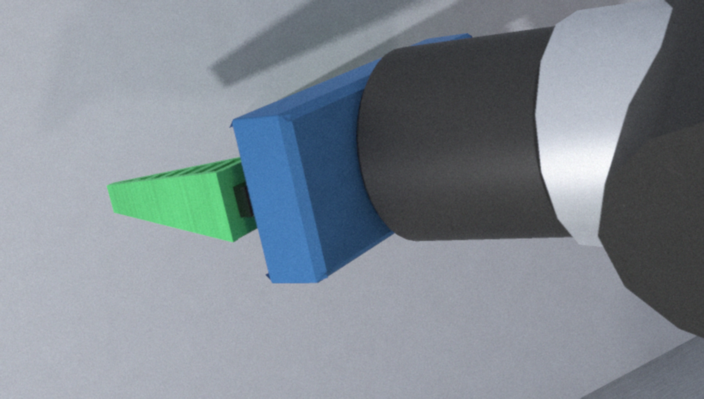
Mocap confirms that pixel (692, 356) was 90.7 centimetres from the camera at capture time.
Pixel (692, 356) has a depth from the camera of 90.7 centimetres.
